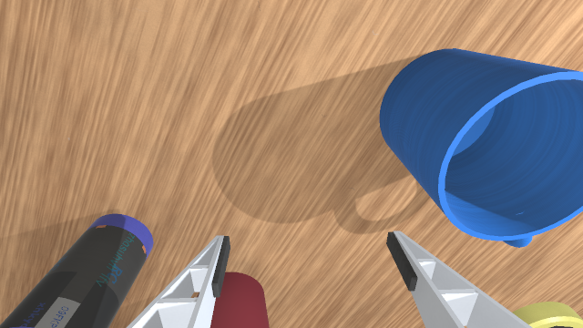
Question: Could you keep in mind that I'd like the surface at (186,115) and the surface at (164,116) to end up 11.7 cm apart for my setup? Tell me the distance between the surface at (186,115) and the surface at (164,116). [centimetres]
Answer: 1.5

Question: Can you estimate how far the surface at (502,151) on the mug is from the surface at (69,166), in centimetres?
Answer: 30.8

